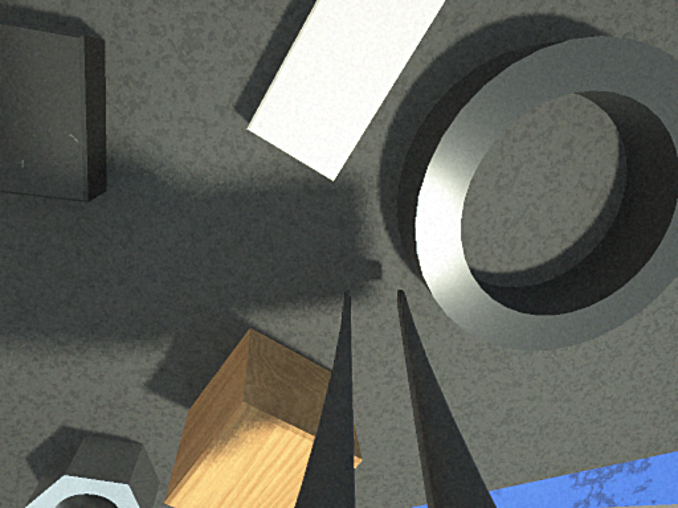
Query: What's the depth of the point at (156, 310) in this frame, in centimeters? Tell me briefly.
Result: About 16.5 cm from the camera.
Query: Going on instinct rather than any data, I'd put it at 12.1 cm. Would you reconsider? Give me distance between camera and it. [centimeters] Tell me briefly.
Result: 16.5 cm from the camera.
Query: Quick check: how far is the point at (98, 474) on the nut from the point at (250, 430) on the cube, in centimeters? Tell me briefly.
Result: Looks like 7.6 cm.
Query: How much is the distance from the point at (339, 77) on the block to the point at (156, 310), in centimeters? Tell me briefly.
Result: Looks like 10.5 cm.
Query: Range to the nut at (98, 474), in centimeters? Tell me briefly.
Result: Approximately 16.6 cm.
